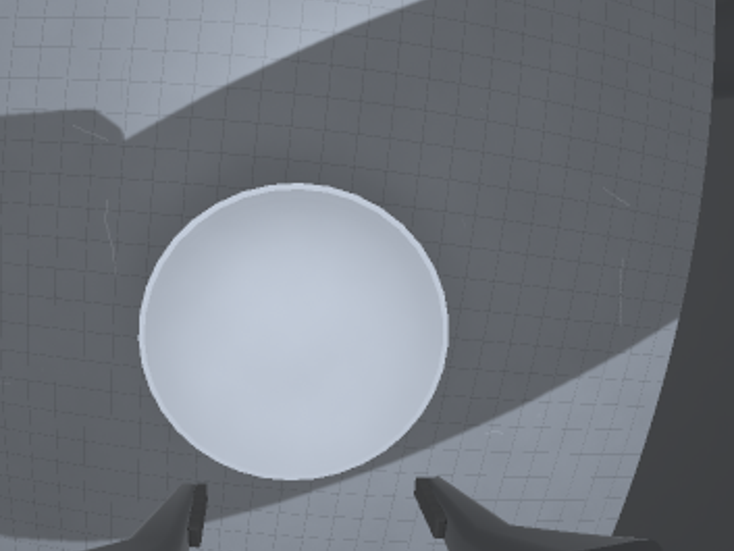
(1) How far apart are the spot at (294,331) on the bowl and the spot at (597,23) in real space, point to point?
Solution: roughly 10.3in
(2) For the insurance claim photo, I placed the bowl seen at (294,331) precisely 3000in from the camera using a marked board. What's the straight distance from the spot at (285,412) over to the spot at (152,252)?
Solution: About 4.7in apart.
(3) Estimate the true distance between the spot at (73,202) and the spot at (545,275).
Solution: Straight line: 11in.
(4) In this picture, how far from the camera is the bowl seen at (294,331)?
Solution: Roughly 13.4in. The 3000in figure must have the wrong number or unit.
